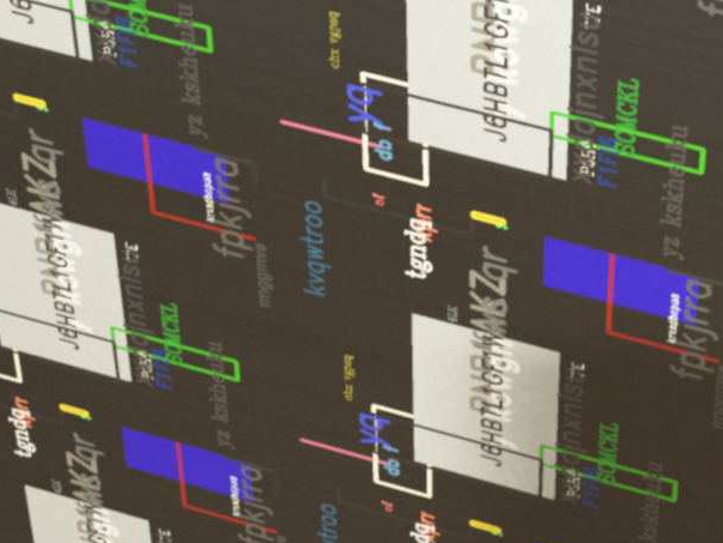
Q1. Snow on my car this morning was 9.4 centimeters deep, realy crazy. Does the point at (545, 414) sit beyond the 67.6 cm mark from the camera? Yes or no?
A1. no

